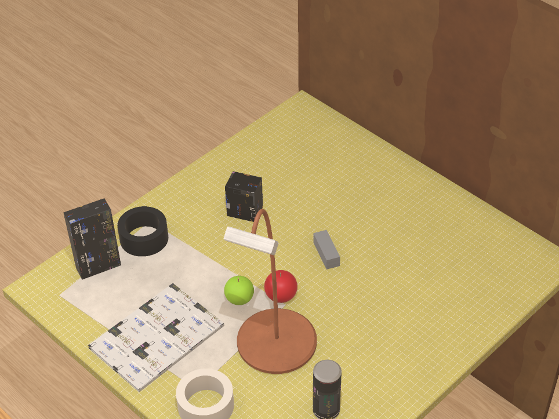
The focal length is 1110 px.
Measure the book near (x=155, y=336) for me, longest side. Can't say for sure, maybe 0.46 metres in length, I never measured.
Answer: 0.23 metres
